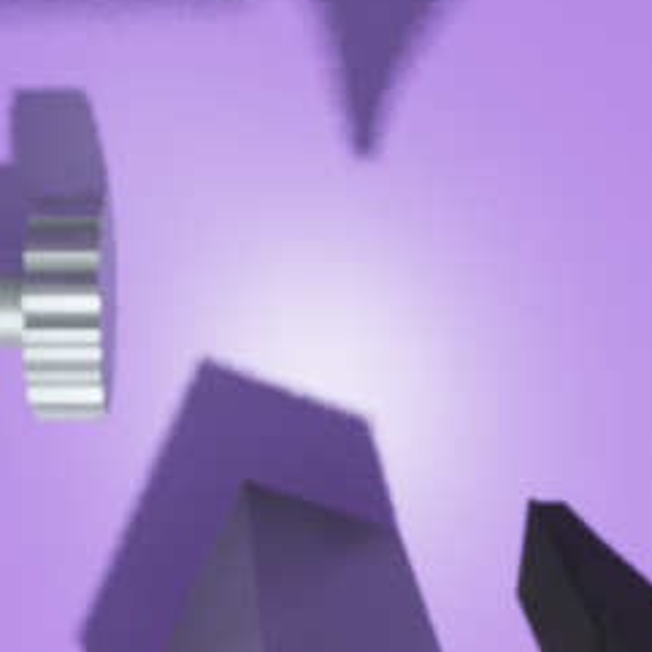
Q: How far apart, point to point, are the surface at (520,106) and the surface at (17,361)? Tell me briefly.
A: About 130 mm apart.
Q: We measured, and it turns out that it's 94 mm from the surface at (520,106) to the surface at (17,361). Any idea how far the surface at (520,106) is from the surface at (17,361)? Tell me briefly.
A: 94 mm
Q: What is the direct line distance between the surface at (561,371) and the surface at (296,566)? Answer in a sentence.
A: I get 58 mm.
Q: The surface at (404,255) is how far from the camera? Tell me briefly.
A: 163 mm from the camera.
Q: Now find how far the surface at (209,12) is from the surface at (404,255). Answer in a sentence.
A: It comes to 52 mm.
